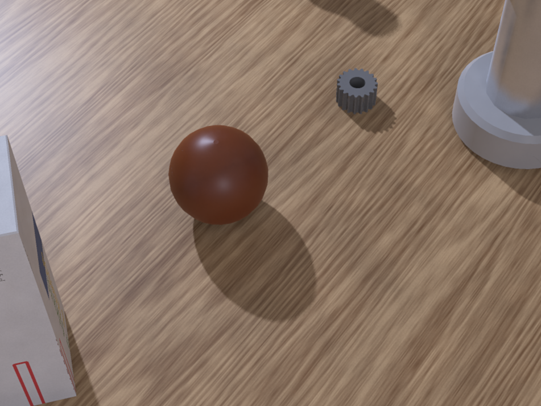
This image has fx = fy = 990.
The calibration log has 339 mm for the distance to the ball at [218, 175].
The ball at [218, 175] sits 339 mm from the camera.
